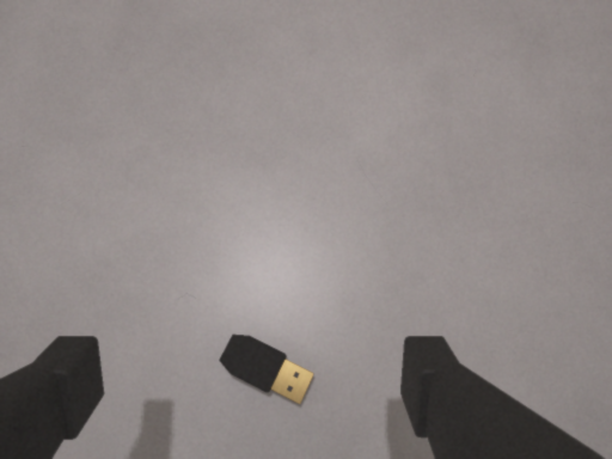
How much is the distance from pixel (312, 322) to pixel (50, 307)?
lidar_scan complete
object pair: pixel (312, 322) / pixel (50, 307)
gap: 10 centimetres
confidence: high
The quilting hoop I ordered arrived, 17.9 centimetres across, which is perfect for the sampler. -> 10 centimetres
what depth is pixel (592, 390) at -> 17.5 centimetres
